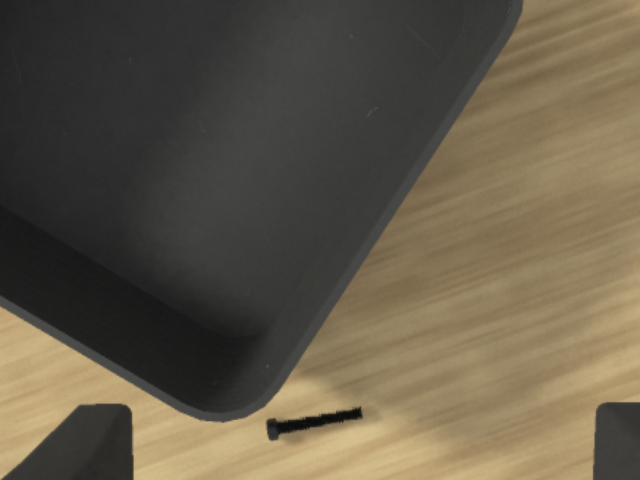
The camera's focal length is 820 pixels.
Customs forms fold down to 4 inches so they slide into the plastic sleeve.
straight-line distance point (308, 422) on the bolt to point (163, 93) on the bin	4.9 inches.
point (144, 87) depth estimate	10.7 inches.
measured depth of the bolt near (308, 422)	11.6 inches.
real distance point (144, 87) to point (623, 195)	6.6 inches.
